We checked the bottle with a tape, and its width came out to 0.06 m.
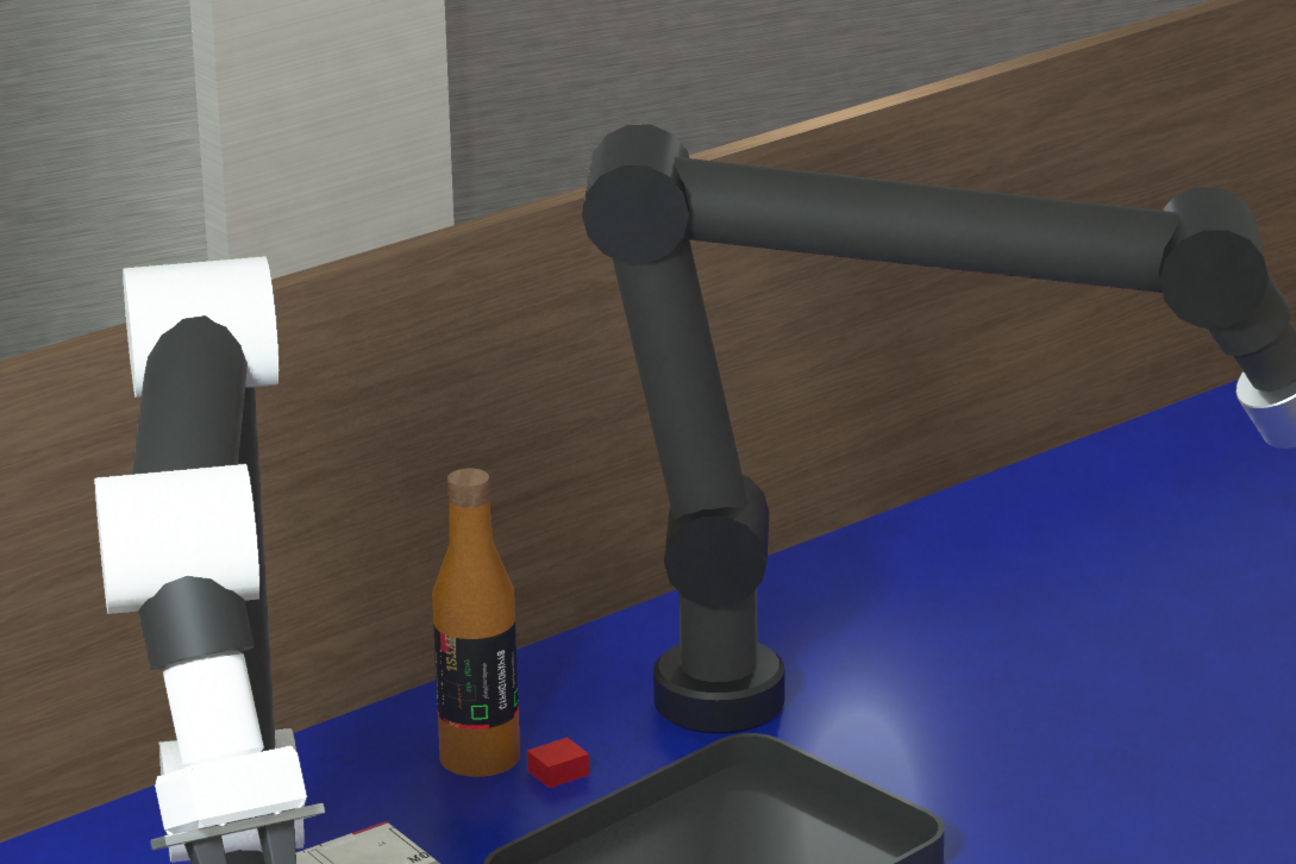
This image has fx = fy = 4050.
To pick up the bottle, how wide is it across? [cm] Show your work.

Real size = 6.0 cm (from the question)
There's nothing to calculate: the width is 6.0 cm.
